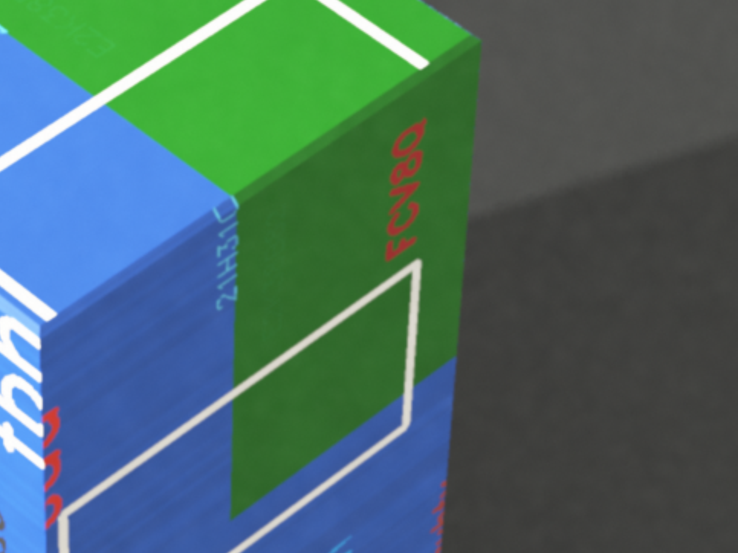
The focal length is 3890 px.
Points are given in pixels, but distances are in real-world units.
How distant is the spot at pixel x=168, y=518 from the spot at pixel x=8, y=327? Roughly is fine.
Approx. 4 centimeters

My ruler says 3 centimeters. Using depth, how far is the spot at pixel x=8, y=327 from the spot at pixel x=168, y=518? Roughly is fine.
3 centimeters

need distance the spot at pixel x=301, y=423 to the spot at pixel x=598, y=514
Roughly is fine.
Approx. 16 centimeters

